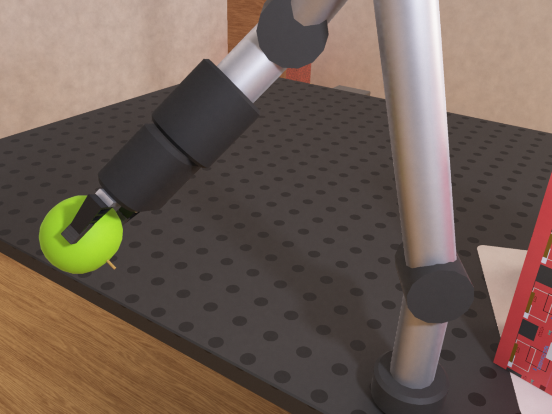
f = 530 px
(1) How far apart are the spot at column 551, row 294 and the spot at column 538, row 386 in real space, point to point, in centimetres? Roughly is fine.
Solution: 11 centimetres.
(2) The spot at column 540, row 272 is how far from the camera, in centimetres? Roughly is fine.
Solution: 53 centimetres.
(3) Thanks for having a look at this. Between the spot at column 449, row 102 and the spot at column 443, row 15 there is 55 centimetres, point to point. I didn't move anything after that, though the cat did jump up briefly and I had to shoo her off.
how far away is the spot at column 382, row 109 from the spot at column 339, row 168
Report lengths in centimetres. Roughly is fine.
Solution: 41 centimetres.
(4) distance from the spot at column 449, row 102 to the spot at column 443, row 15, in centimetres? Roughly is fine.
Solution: 55 centimetres.
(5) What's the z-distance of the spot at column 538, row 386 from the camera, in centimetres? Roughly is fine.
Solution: 57 centimetres.
